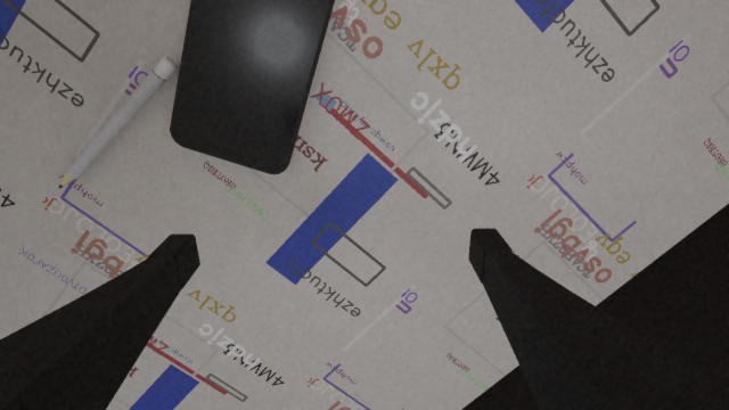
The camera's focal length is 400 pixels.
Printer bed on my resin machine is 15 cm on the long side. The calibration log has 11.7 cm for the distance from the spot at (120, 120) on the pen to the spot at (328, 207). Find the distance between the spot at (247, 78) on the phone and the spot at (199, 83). About 2.4 cm.
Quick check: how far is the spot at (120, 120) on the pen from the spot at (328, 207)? 11.7 cm.
